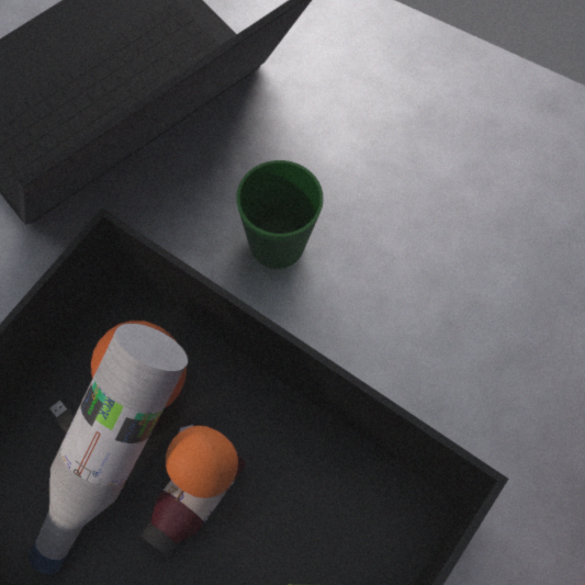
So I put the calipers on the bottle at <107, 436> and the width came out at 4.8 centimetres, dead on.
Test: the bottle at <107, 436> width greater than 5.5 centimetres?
no
